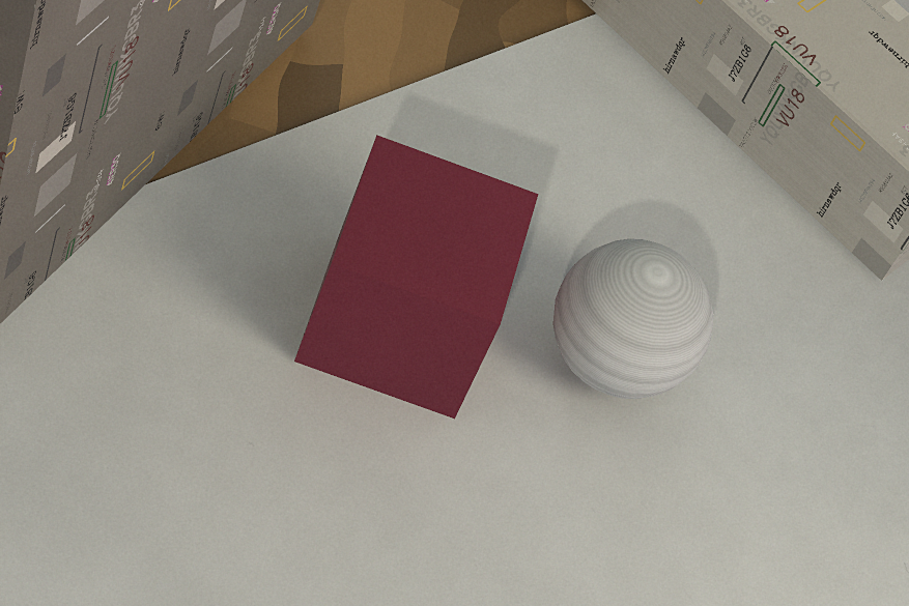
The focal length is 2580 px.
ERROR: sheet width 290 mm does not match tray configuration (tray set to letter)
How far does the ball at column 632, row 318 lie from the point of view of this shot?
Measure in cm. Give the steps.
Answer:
Physical span ≈ 4.2 cm
Edge pixels: (554, 318), (712, 318)
Span in pixels = 712 − 554 = 158 px
Distance from the camera = focal length × physical span / span in pixels = 2580 × 4.2 / 158 = 68.6 cm
